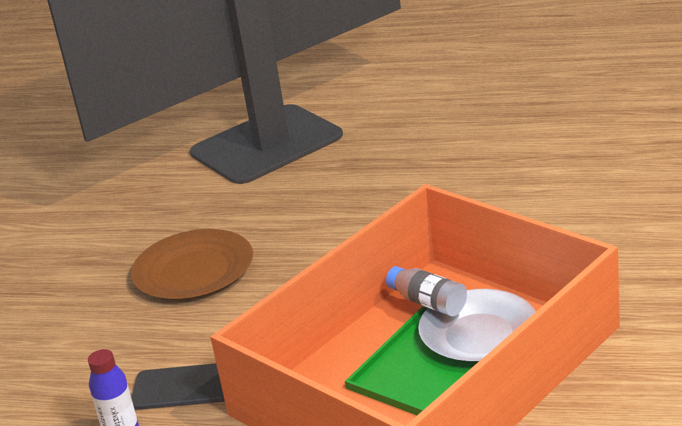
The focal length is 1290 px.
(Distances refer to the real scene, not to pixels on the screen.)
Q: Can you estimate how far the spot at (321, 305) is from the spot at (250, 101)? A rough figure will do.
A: Around 2 feet, point to point.
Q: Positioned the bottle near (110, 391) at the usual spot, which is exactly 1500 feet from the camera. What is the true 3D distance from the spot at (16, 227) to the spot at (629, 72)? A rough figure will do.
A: approx 3 feet
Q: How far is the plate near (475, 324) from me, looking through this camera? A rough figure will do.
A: 5 feet, roughly.
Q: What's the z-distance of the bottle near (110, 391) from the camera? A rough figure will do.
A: I think there's been a mix-up: it looks like 5 feet, not 1500 feet.
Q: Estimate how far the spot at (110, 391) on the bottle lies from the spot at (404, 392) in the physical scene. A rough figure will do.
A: Somewhere around 1 foot.
